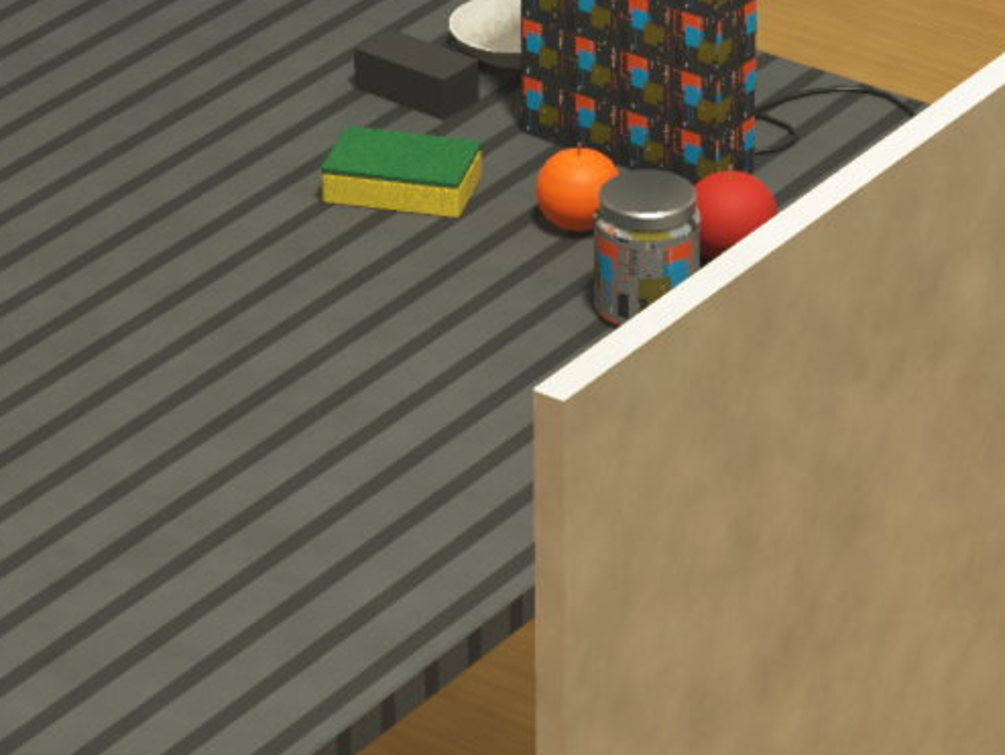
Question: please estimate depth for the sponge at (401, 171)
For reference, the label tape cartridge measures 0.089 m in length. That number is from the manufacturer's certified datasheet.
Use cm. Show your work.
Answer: Physical size ≈ 11.8 cm
Edge pixels: (324, 163), (478, 180)
Size in the image = √((478 − 324)² + (180 − 163)²) = 155 px
Focal length ≈ 4800 px
Distance from the camera = focal length × physical size ÷ size in the image = 4800 × 11.8 ÷ 155 = 365.4 cm
